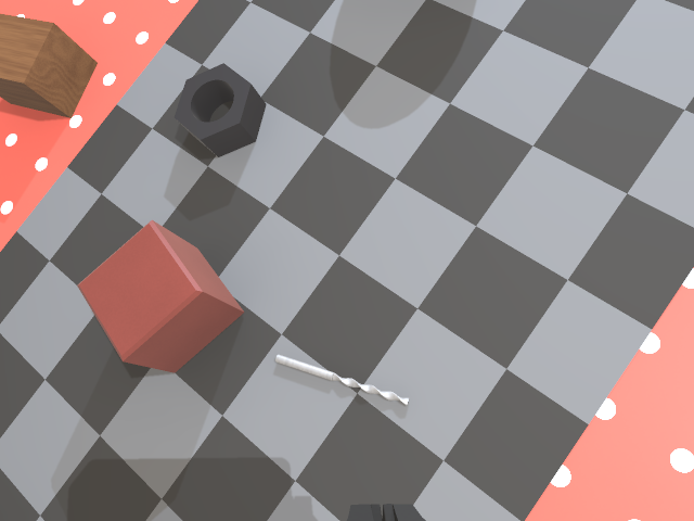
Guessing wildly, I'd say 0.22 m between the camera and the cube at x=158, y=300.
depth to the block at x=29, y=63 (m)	0.28
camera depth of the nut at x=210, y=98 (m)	0.27
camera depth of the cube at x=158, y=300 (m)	0.21
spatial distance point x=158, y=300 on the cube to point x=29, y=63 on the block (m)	0.14
